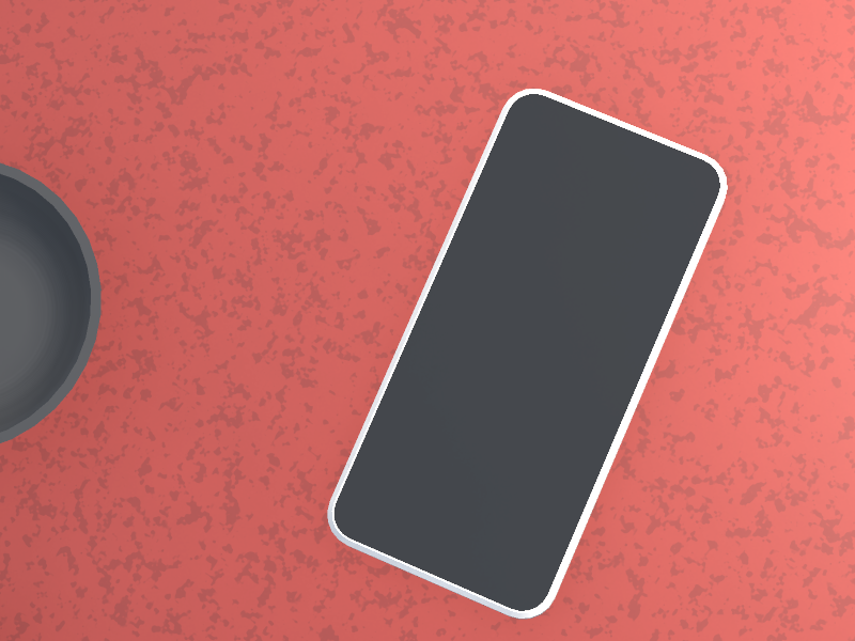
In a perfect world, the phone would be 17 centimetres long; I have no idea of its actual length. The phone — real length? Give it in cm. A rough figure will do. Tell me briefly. The span of the phone along its longest direction is 14 centimetres.
